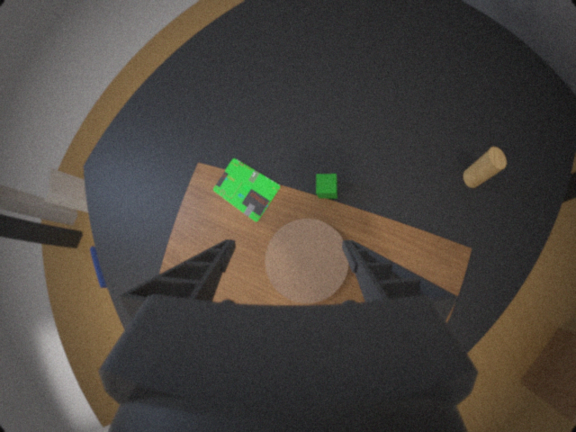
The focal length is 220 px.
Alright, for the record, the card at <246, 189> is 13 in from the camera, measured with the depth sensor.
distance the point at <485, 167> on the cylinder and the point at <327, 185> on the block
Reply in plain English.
It comes to 8 in.
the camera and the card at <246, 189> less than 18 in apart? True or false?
True.
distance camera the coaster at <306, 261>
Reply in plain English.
It's 11 in away.
